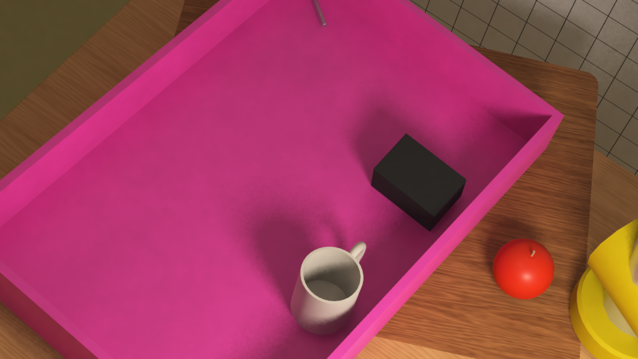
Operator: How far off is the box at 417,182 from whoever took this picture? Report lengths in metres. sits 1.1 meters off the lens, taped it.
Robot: It's 1.1 meters, as stated.
